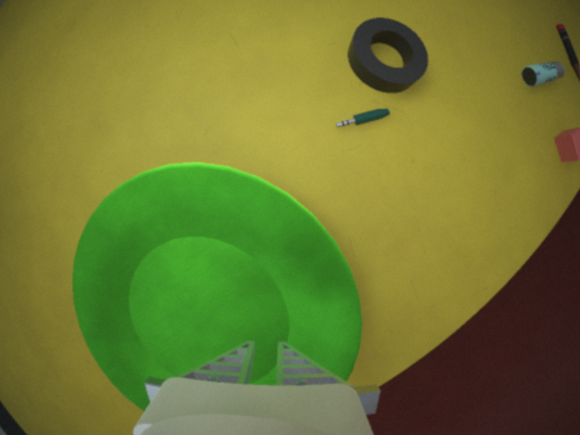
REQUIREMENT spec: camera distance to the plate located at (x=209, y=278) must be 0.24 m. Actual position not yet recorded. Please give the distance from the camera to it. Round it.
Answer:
Maybe 0.18 m.
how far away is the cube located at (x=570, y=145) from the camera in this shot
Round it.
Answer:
The cube located at (x=570, y=145) sits about 0.15 m away.
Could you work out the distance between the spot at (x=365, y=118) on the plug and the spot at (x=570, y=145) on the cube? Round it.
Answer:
About 0.22 m.
